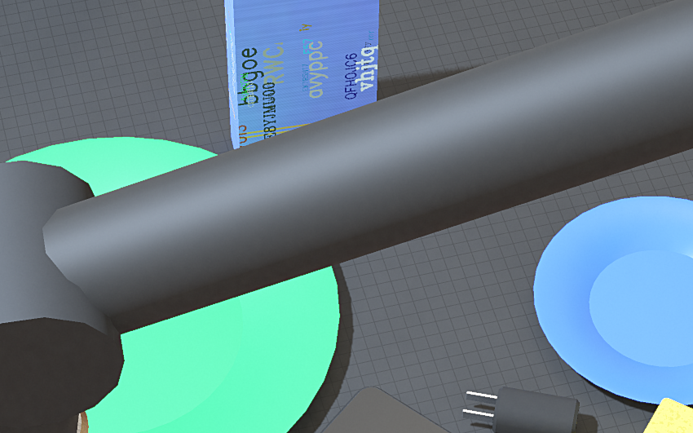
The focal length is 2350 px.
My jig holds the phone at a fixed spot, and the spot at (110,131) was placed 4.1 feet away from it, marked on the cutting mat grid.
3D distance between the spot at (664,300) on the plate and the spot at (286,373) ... 0.6 feet
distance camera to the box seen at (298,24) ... 3.8 feet
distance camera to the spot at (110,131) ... 4.1 feet
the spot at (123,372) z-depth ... 3.8 feet
